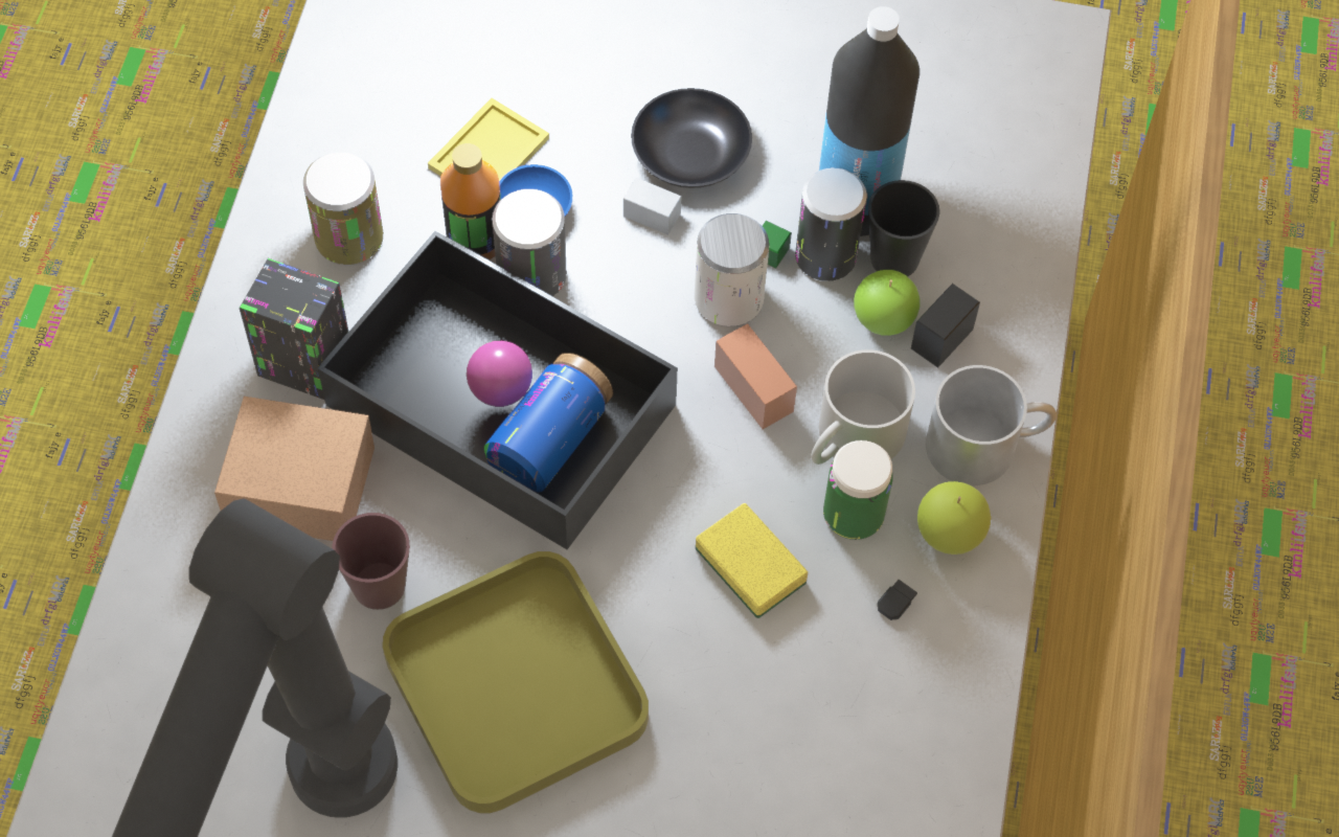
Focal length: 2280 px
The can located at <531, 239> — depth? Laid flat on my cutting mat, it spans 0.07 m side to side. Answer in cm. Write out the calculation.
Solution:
Physical size = 7.0 cm (given)
Edges: (494, 244), (565, 241)
Size in the image = √((565 − 494)² + (244 − 241)²) = 71 px
Distance = focal length × physical size ÷ size in the image = 2280 × 7.0 ÷ 71 = 224.8 cm
